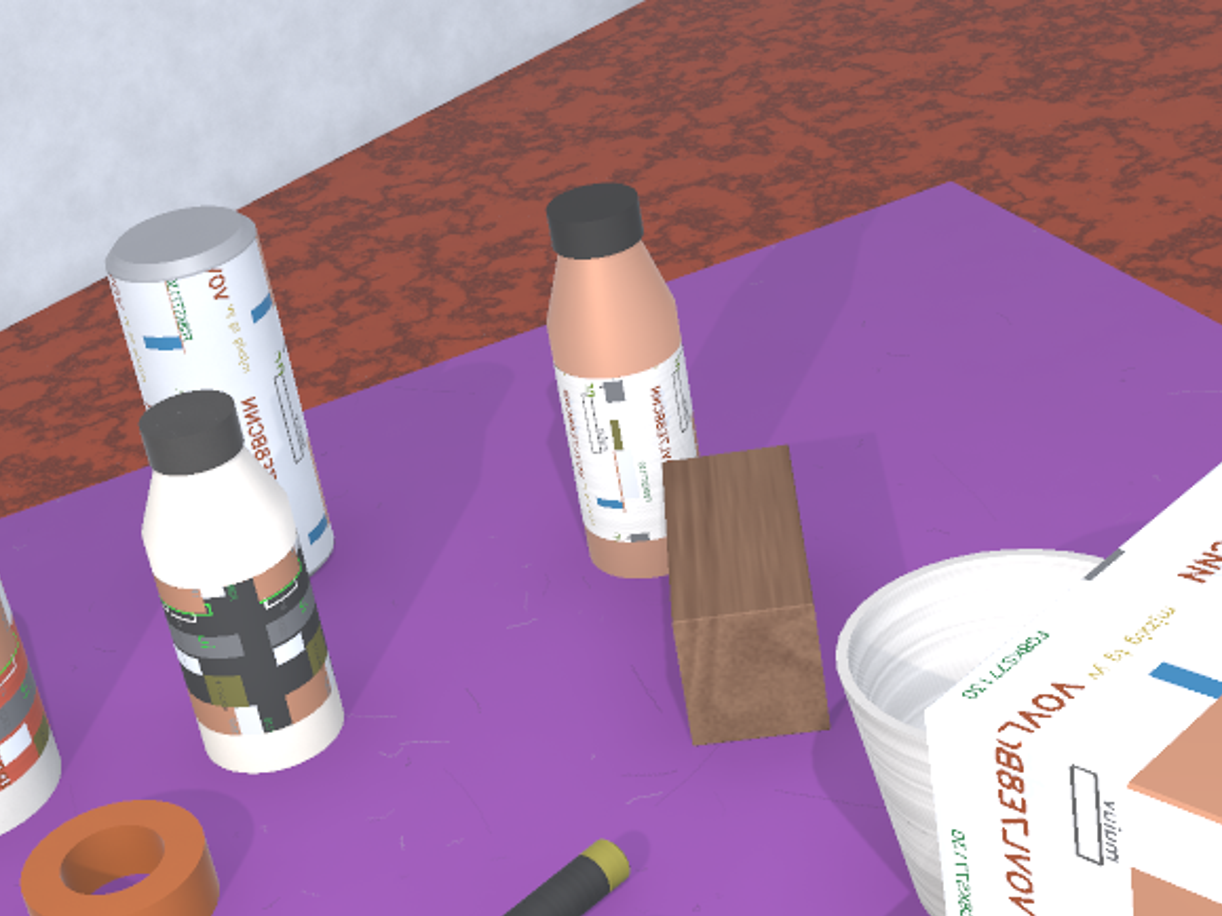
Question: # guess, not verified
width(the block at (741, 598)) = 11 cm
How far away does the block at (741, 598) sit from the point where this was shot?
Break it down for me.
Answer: True size: about 4.1 cm
Opposite edges: (671, 606), (809, 586)
Size in the image = sqrt((809 - 671)^2 + (606 - 586)^2) = 139 px
Focal length: about 2340 px
Depth = focal length * true size / size in the image = 2340 * 4.1 / 139 = 69.0 cm
